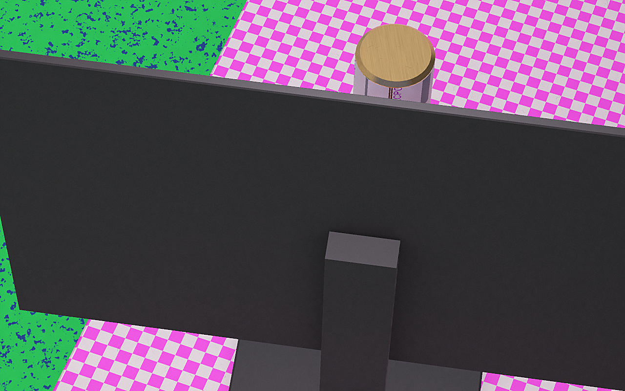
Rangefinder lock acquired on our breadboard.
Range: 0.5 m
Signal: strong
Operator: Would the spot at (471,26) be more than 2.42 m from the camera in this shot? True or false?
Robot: False.
